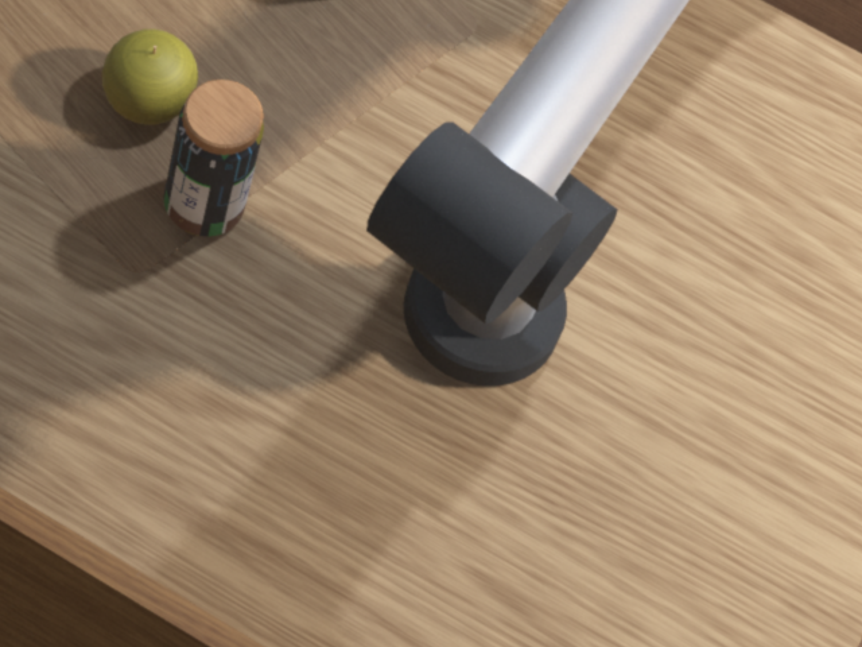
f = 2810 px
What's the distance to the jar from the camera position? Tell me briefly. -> In camera coordinates, the jar has a depth of 229 cm.
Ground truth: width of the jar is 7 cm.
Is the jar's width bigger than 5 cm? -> Yes
